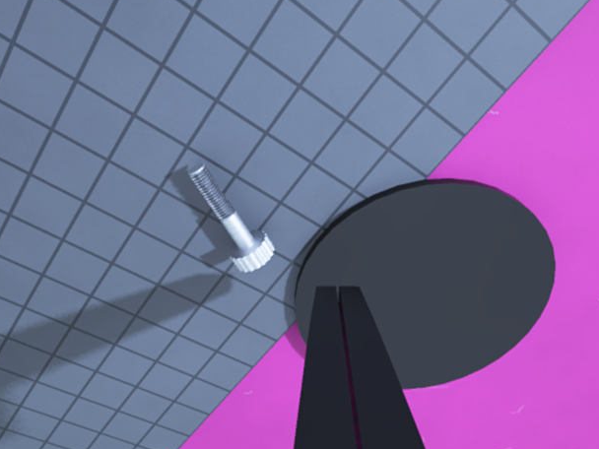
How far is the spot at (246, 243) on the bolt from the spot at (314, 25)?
Going straight from the spot at (246, 243) on the bolt to the spot at (314, 25) covers 7 cm.

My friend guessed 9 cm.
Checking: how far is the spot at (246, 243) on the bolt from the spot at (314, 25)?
A string stretched from the spot at (246, 243) on the bolt to the spot at (314, 25) would measure 7 cm.

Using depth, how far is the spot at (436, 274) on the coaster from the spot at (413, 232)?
The straight-line distance between the spot at (436, 274) on the coaster and the spot at (413, 232) is 2.2 cm.

